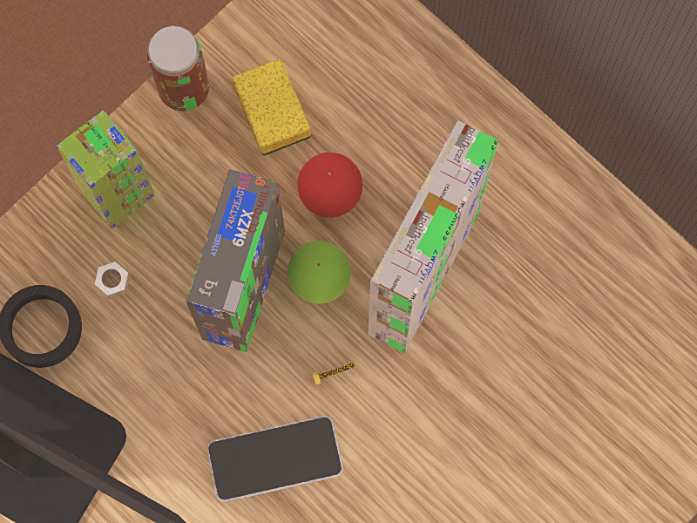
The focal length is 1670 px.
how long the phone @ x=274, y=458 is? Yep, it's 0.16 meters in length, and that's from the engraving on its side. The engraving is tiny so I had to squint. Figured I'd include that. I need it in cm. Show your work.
True span: about 16.0 cm (as stated)
Answer: 16.0 cm
